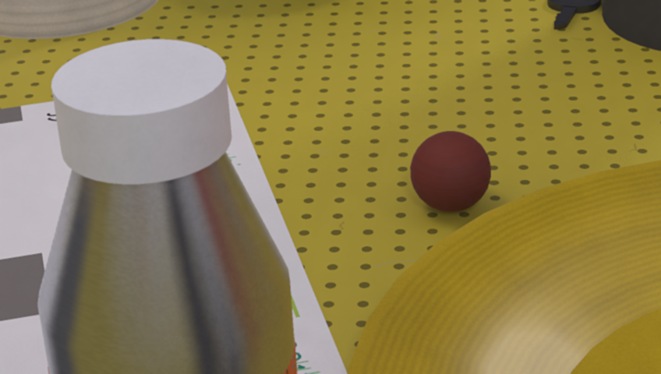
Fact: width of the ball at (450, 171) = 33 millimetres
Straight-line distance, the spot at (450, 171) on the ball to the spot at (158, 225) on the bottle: 303 millimetres.
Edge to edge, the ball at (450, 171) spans 33 millimetres.
